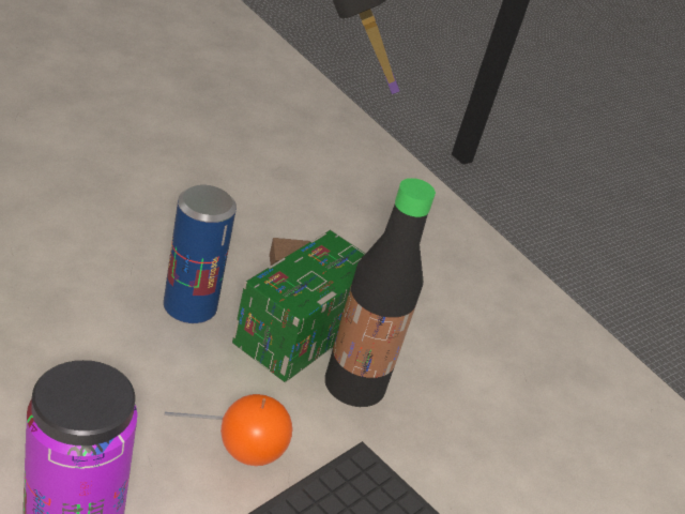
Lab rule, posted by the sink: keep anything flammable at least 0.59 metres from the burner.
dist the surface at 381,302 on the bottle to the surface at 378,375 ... 0.089 metres
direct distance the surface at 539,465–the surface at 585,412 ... 0.097 metres
